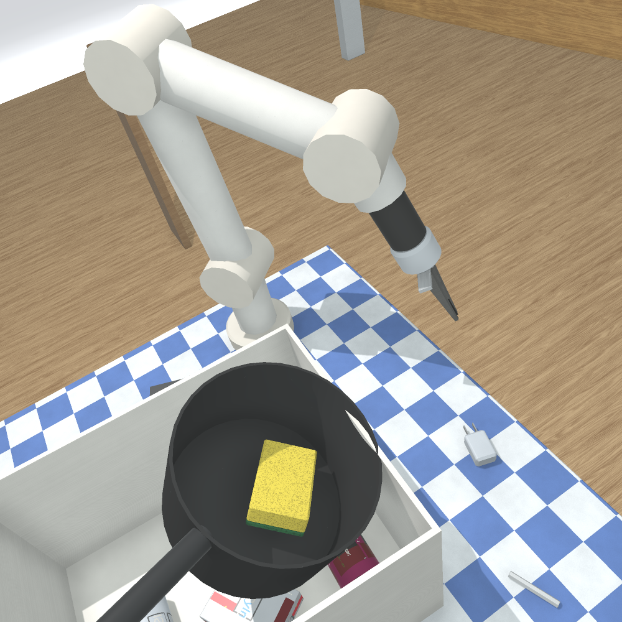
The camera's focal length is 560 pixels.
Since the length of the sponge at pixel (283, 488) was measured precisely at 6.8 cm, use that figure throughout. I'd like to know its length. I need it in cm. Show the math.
Actual size ≈ 6.8 cm (as stated)
No estimate is needed, so the answer is 6.8 cm.
